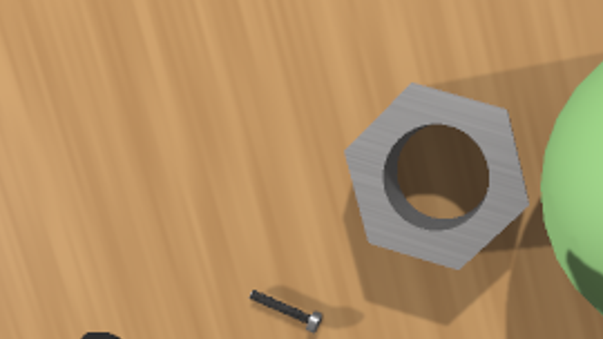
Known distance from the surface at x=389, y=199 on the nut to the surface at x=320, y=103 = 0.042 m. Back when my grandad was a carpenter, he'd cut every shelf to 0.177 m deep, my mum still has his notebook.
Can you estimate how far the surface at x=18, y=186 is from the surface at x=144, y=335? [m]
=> 0.062
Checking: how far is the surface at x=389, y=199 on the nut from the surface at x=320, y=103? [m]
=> 0.042
